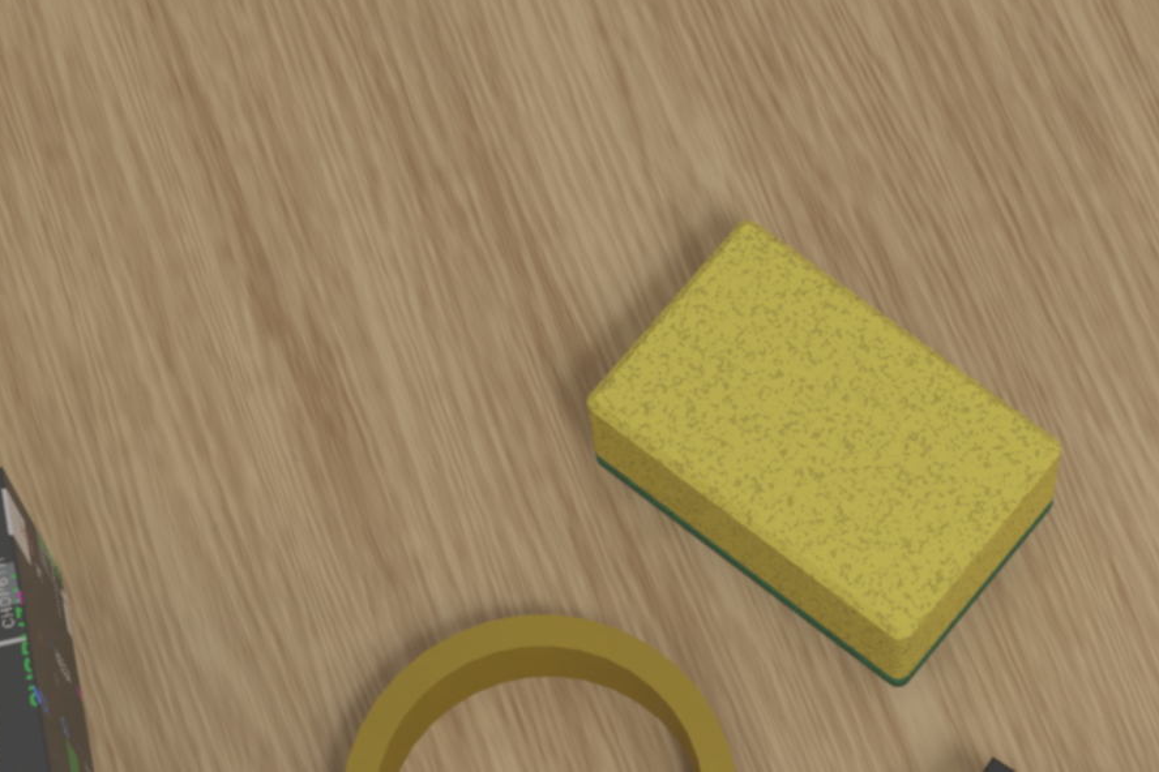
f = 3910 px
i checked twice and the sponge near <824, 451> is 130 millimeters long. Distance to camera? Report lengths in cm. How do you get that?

Physical size = 13.0 cm (from the question)
Opposite edges: (654, 320), (994, 578)
Size in pixels = sqrt((994 - 654)^2 + (578 - 320)^2) = 427 px
Depth = focal length * physical size / size in pixels = 3910 * 13.0 / 427 = 119.0 cm
